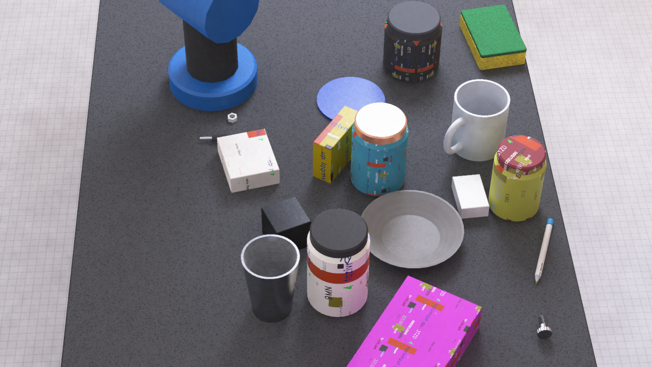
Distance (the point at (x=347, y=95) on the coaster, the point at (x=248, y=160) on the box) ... 0.22 m
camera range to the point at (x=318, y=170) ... 1.87 m
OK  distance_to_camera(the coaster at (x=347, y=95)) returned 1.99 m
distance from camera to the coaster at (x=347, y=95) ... 1.99 m
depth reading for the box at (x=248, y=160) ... 1.86 m
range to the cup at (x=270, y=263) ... 1.7 m
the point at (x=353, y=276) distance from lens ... 1.65 m
